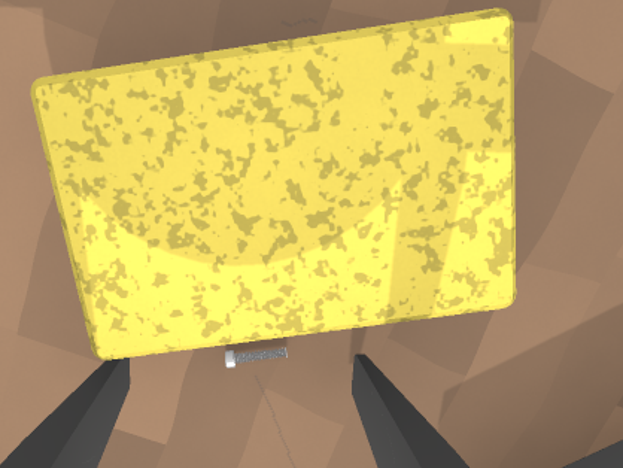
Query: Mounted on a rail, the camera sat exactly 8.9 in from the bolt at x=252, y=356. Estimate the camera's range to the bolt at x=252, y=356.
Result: In camera coordinates, the bolt at x=252, y=356 has a depth of 8.9 in.
